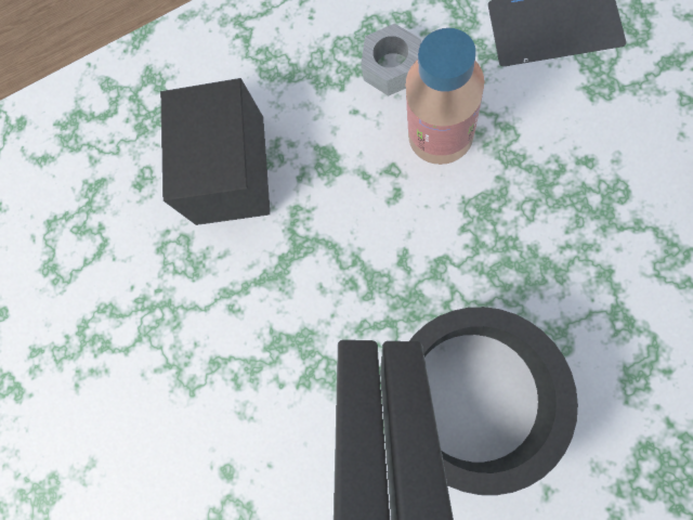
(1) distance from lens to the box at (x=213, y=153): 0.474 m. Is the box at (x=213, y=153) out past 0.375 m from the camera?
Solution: Yes
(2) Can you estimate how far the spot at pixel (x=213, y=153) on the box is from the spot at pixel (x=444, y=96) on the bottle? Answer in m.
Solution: Approximately 0.197 m
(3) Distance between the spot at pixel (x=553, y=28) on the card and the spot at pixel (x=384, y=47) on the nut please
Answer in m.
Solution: Approximately 0.164 m
